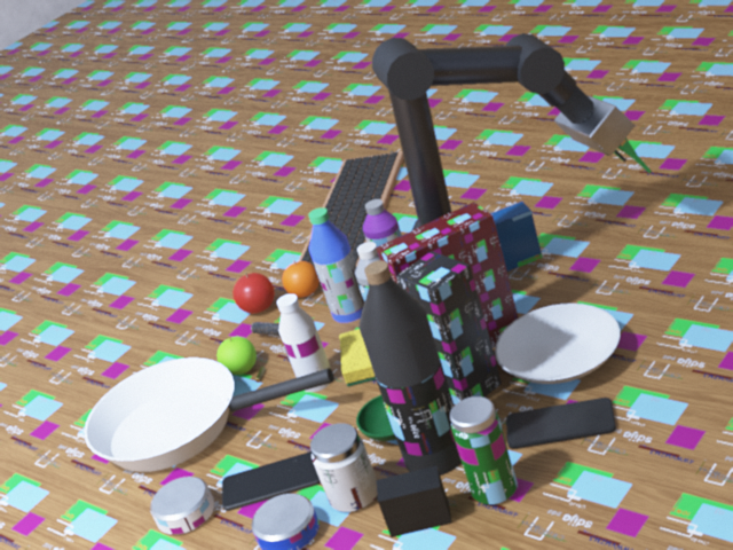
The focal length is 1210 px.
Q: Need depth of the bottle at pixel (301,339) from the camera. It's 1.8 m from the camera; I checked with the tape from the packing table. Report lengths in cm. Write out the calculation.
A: Distance from the camera ≈ 180.0 cm (given)
So the depth is 180.0 cm.
